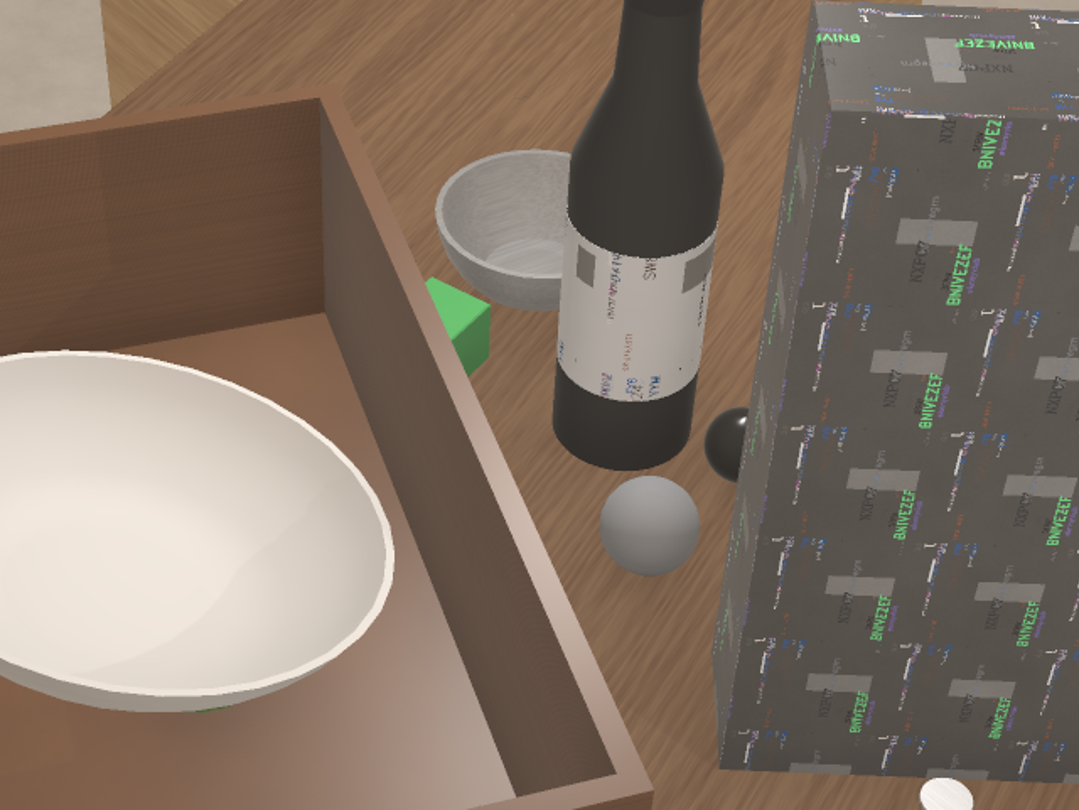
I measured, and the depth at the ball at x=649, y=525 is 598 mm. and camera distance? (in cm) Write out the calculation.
Distance from the camera = 59.8 cm (as stated)
So the depth is 59.8 cm.
